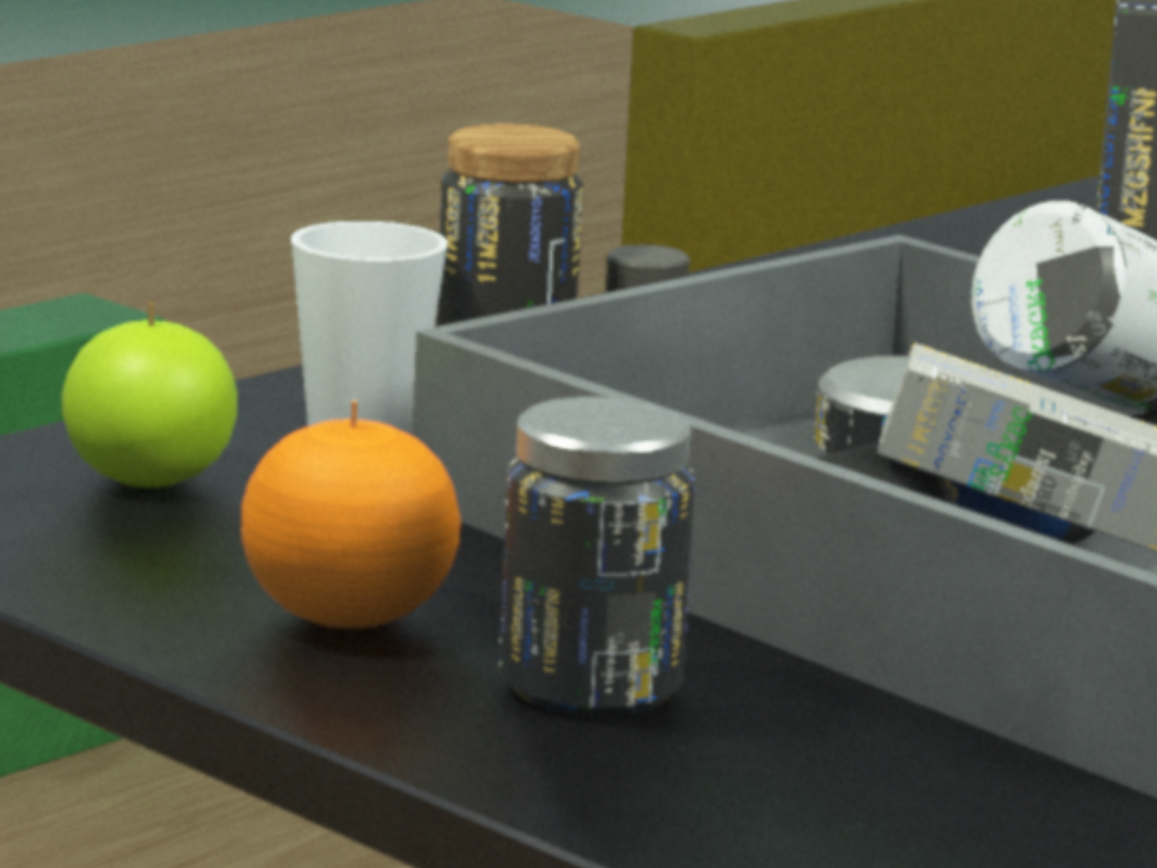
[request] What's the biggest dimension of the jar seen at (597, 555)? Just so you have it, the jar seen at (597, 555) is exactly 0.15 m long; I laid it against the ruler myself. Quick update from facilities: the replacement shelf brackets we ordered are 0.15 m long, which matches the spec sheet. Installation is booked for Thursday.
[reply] 0.15 m.
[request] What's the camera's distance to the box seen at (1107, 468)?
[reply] Around 1.83 m.
